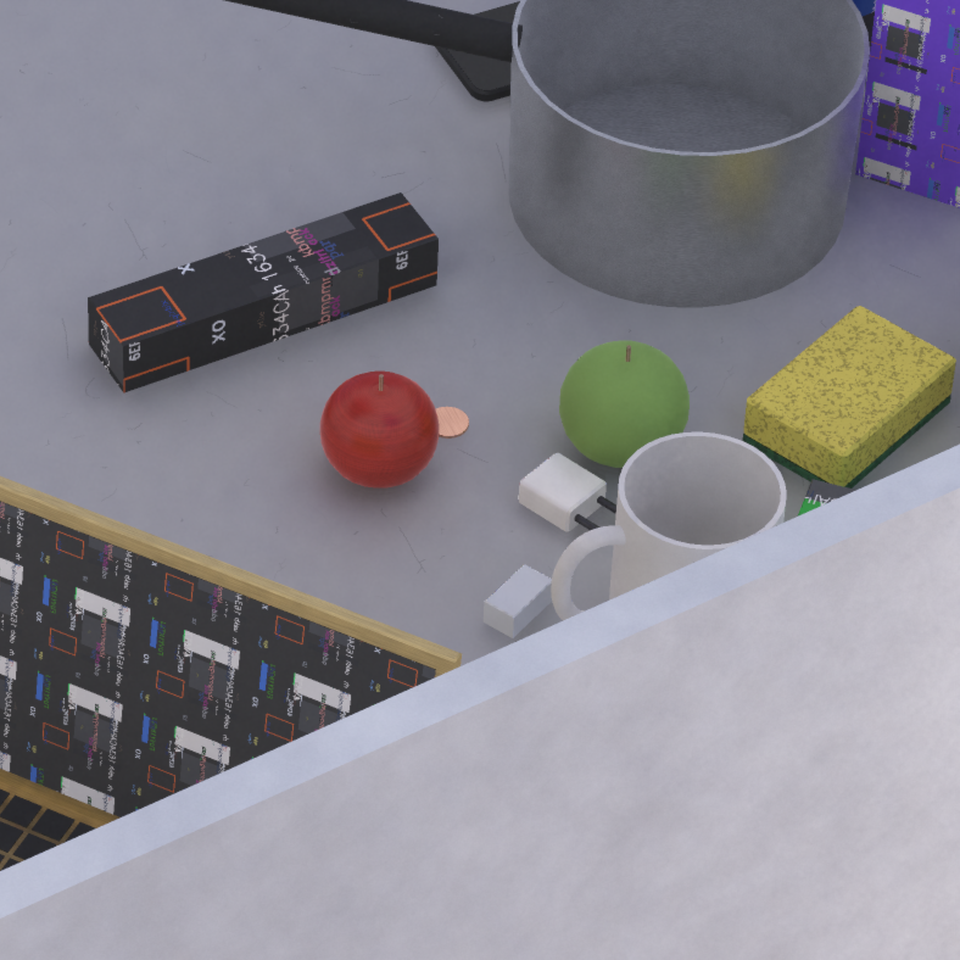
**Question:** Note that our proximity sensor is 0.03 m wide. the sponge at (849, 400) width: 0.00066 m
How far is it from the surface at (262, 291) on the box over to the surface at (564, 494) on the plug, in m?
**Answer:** 0.21 m

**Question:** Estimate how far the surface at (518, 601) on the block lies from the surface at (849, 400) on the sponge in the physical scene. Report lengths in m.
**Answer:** 0.23 m

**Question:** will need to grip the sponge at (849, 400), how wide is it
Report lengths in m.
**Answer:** About 0.07 m, going by the photo. Is 0.00066 m a typo?

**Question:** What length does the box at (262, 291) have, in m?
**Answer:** 0.2 m

